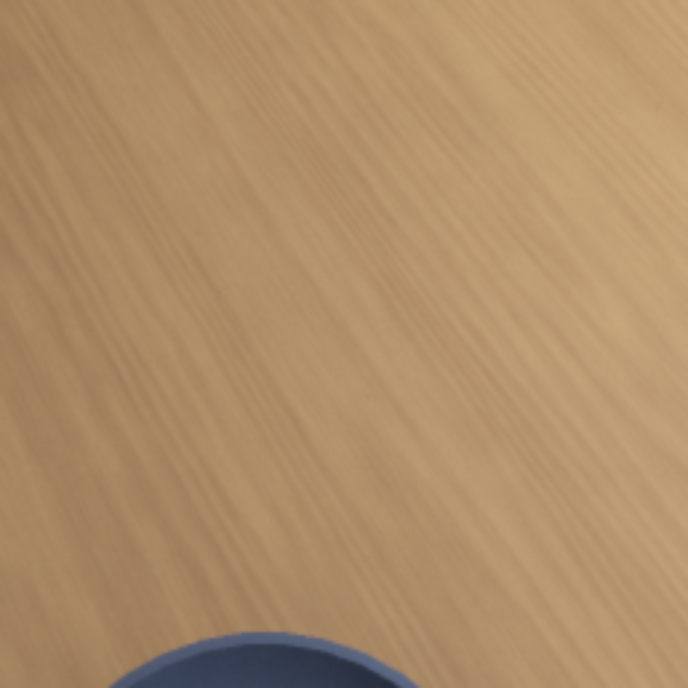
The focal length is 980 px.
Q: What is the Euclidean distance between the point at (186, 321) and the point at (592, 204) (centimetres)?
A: 14.7
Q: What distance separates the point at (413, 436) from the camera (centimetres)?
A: 29.6
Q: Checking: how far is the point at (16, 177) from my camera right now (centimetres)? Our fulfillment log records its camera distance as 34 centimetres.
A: 34
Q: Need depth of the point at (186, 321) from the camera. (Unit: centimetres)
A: 31.3
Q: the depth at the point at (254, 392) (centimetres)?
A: 30.1
